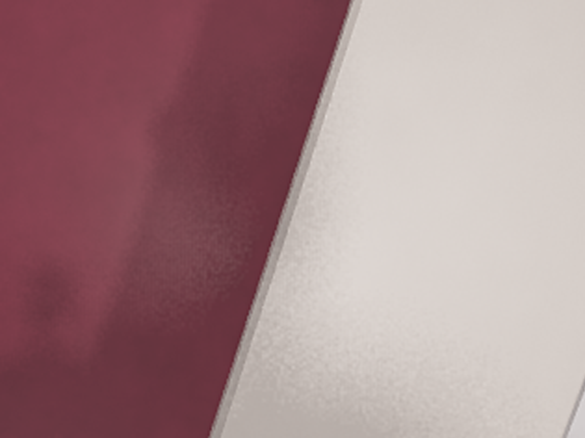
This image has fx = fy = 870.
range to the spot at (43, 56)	1.032 m
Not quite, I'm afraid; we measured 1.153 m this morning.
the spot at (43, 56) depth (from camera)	1.153 m
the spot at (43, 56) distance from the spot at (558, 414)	1.035 m
